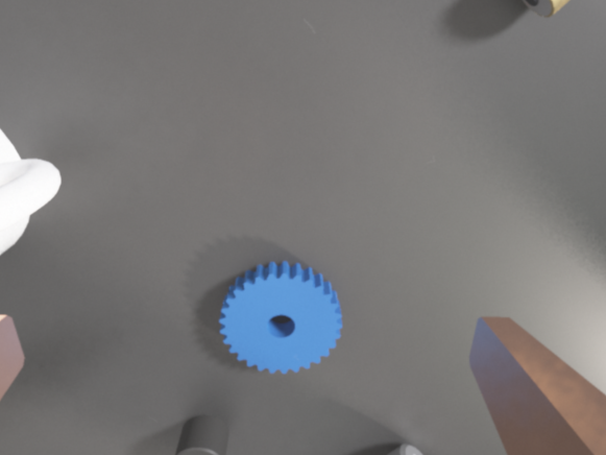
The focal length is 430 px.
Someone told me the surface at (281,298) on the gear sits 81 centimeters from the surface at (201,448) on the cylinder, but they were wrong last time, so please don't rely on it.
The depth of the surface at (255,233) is 18.6 centimeters.
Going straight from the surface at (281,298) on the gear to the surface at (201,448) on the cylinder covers 8.8 centimeters.
